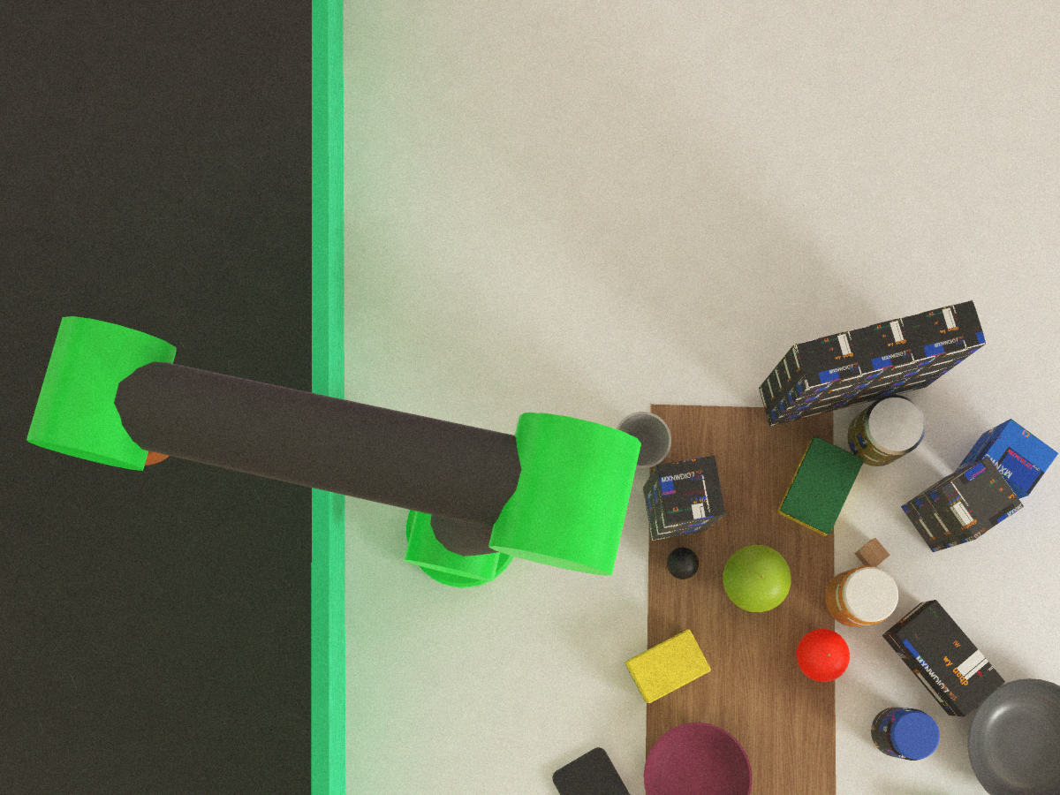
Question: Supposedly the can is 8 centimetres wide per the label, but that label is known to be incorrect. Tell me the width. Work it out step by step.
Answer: Depth: about 185.7 cm
Endpoints: (868, 406), (904, 454)
Size in the image = sqrt((904 - 868)^2 + (454 - 406)^2) = 60 px
Focal length: about 1540 px
True size = depth * size in the image / focal length = 185.7 * 60 / 1540 = 7.2 cm
